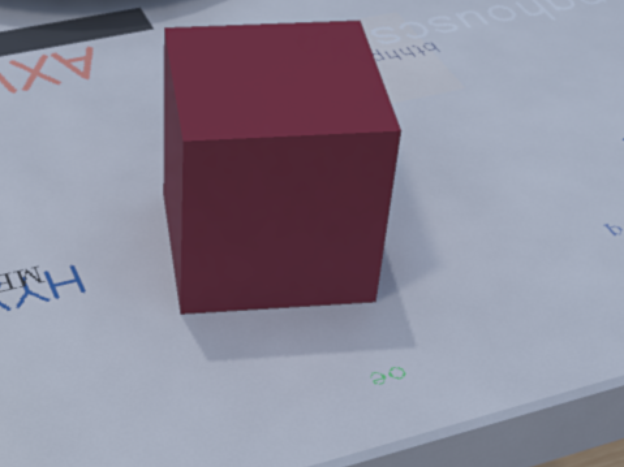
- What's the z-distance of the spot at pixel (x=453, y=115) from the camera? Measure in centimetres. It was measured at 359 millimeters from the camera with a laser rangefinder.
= 35.9
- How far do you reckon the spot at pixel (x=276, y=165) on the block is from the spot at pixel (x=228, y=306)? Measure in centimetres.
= 3.9
